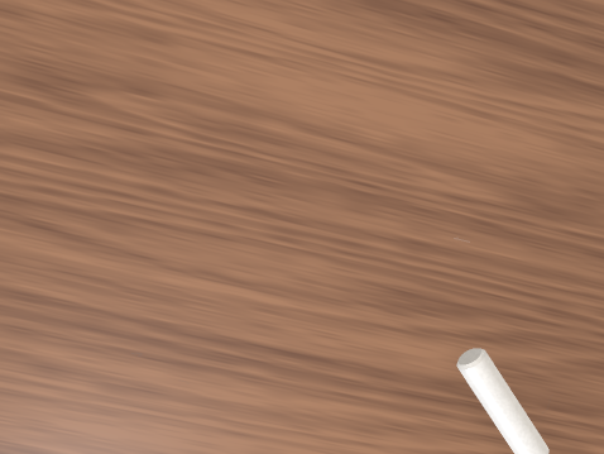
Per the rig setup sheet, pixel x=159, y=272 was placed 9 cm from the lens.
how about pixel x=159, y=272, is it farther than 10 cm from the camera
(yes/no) no
